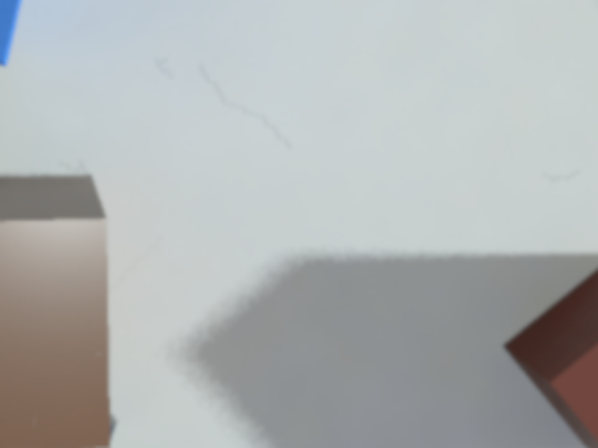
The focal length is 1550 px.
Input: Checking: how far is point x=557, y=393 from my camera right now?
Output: 0.257m.
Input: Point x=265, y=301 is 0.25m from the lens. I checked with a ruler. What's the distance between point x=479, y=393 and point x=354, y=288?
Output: 0.027m.
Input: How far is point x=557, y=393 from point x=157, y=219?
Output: 0.065m.
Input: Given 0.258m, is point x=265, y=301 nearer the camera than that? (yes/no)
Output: Yes.
